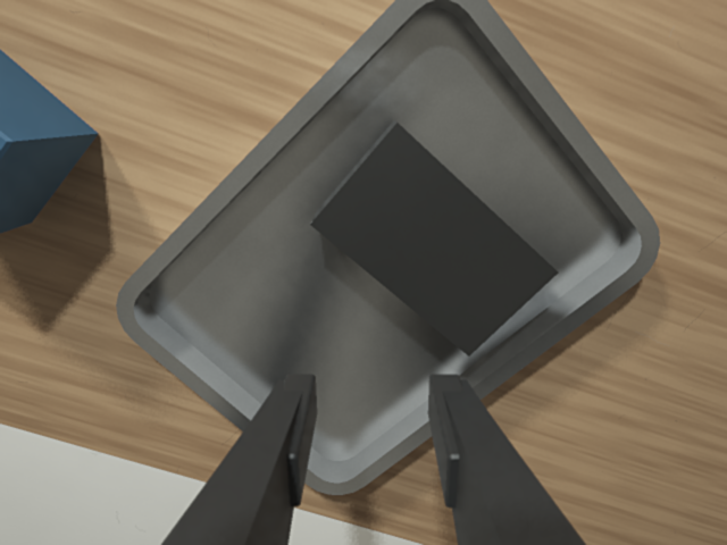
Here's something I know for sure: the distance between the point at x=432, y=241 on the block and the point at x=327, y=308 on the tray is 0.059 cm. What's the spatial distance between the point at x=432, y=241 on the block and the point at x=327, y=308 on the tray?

It looks closer to 0.059 m, so I'd double-check that 0.059 cm.

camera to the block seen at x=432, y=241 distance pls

It's about 0.17 m away.

